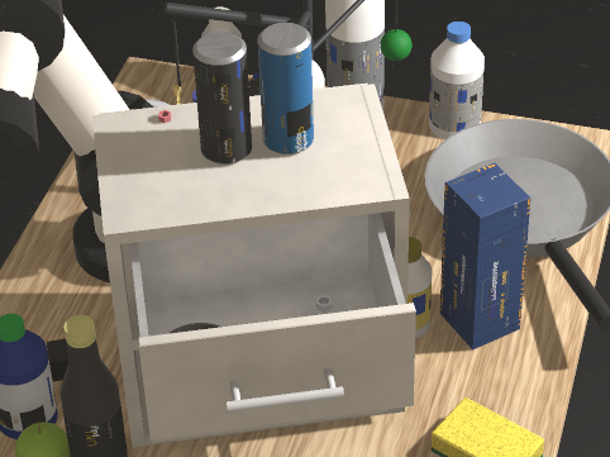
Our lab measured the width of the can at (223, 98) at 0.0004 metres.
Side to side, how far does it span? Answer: About 0.05 metres, going by the photo. Is 0.0004 metres a typo?
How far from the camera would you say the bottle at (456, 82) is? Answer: 2.21 metres
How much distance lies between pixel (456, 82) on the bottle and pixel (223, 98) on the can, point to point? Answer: 0.59 metres
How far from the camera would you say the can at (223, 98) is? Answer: 1.7 metres
